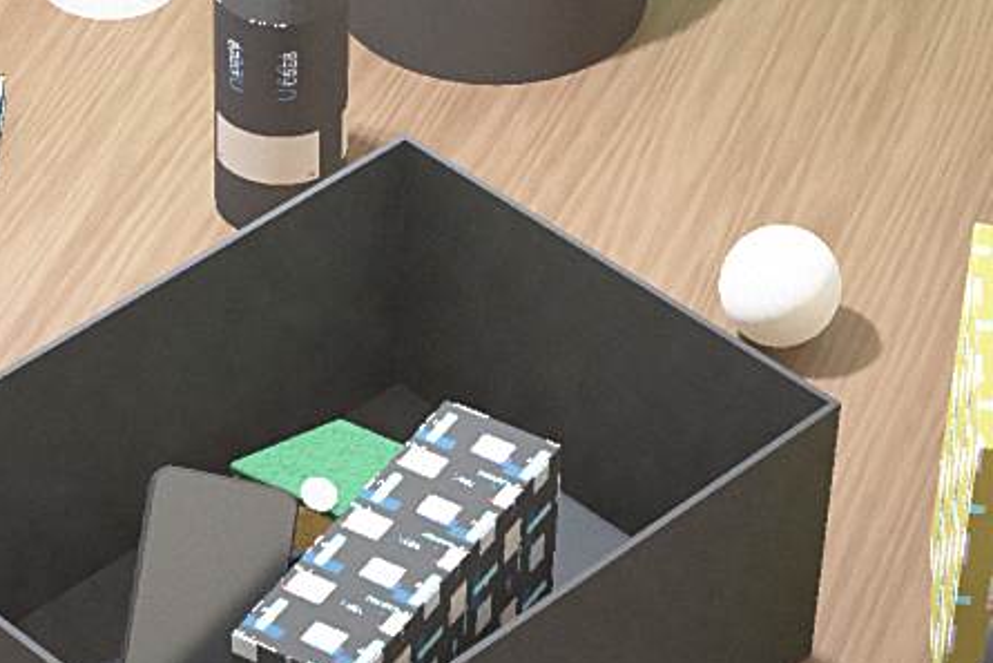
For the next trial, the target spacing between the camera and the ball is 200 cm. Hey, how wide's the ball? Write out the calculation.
Depth: about 236.7 cm
Edges: (721, 285), (840, 285)
Size in the image = 840 - 721 = 119 px
Focal length: about 4320 px
True size = depth * size in the image / focal length = 236.7 * 119 / 4320 = 6.5 cm
